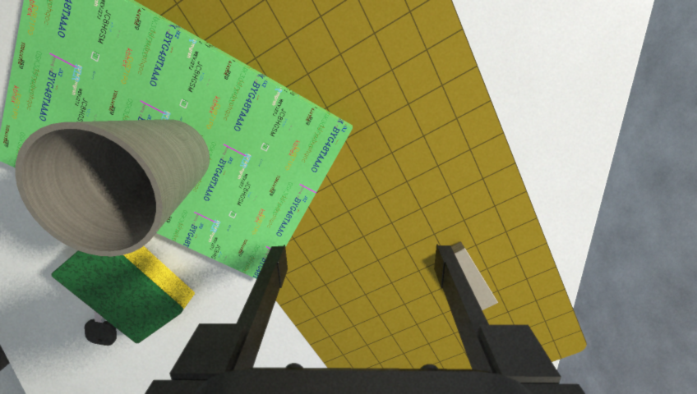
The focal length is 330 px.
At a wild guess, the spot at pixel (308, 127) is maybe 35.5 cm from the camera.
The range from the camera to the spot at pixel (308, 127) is 23.3 cm.
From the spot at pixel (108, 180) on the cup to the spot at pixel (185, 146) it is 5.5 cm.
